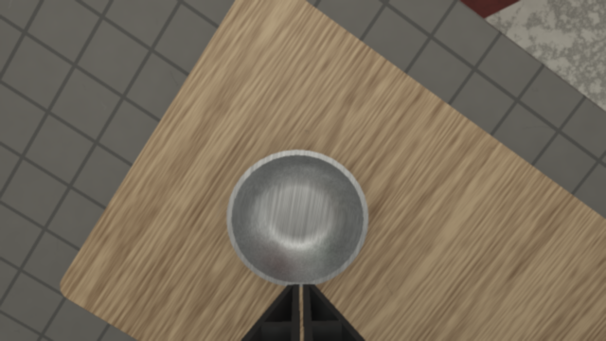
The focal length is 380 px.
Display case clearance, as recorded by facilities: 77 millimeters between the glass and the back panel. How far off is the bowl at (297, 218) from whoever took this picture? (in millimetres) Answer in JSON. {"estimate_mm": 248}
